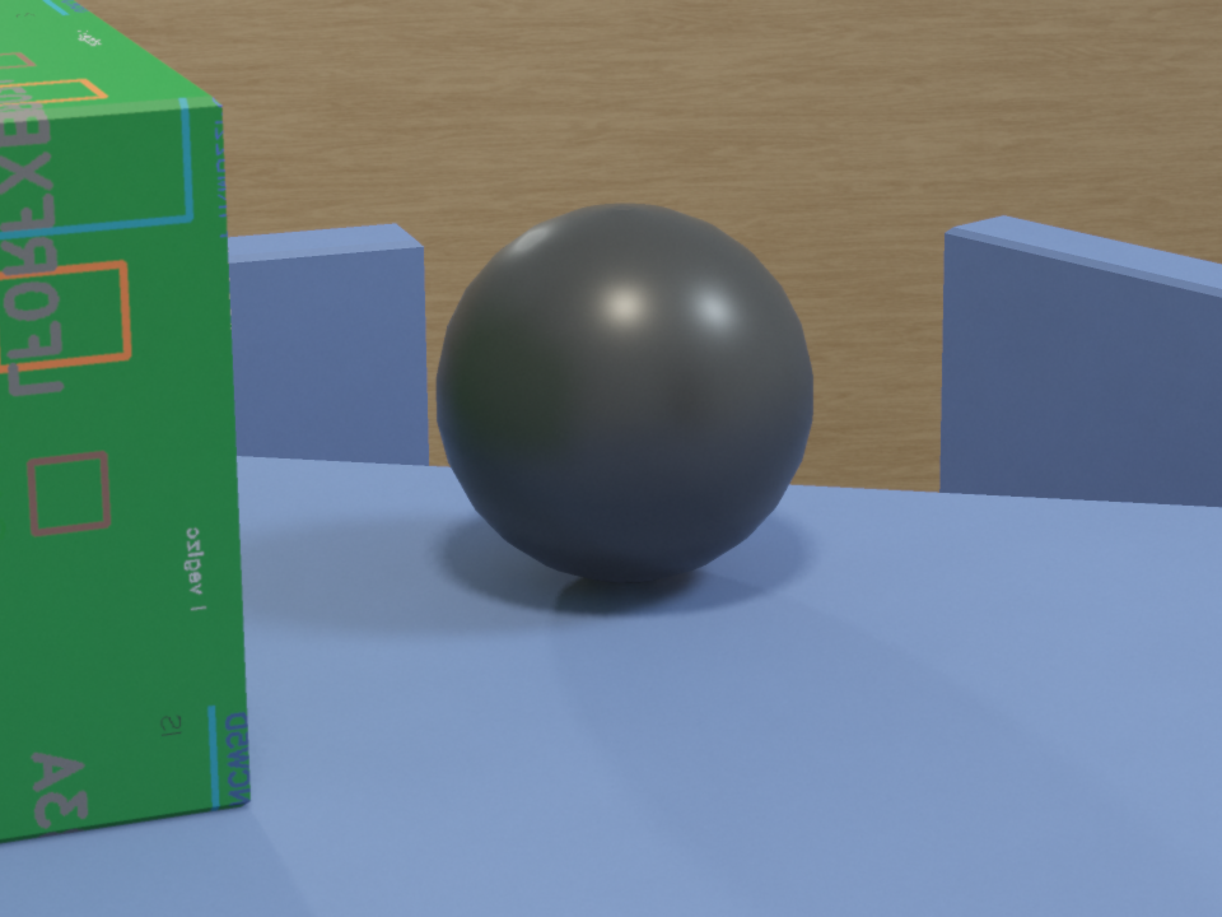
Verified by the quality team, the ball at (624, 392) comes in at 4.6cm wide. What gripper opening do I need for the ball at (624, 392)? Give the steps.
Physical size = 4.6 cm (as stated)
There's nothing to calculate: the width is 4.6 cm.
